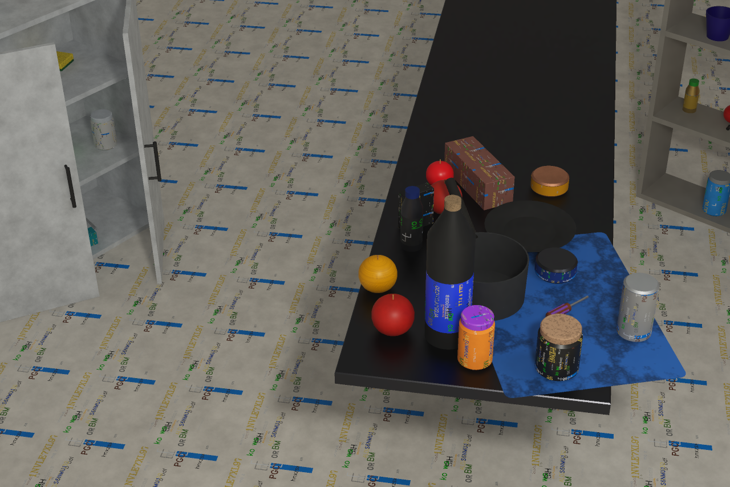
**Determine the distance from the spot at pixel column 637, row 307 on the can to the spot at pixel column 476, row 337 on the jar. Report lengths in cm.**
approx. 32 centimeters

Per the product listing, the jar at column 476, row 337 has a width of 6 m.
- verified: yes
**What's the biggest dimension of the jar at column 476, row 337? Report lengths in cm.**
approx. 12 centimeters

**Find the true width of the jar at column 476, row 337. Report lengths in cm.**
Roughly 6 centimeters. The 6 m figure must have the wrong number or unit.

